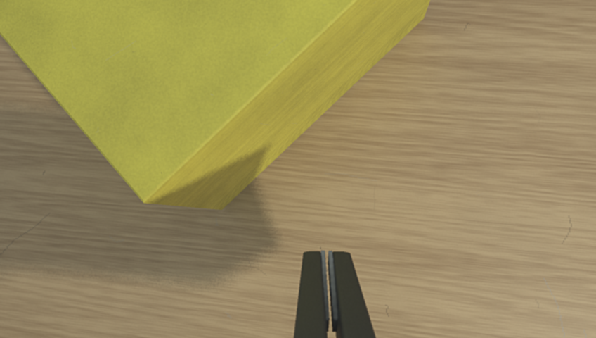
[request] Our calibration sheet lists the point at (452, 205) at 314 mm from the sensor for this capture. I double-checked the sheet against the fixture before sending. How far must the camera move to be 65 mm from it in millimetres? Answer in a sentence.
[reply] Going by the figure you gave, it's 249 mm.
